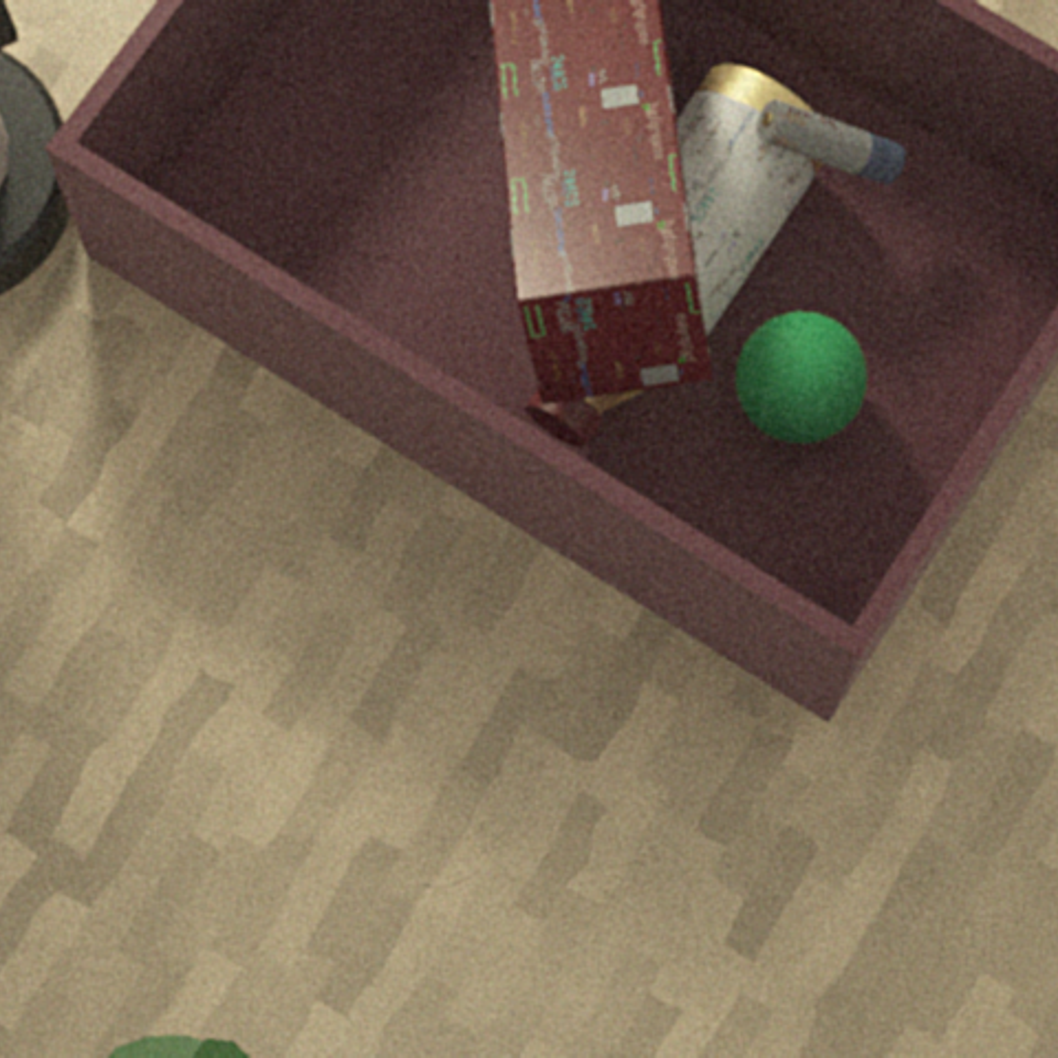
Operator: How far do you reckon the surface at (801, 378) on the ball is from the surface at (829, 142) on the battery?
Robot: Approx. 101 millimetres.
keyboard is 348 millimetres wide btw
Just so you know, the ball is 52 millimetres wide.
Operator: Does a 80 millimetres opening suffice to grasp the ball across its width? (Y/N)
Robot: Y.
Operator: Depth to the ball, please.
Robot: Approx. 1221 millimetres.
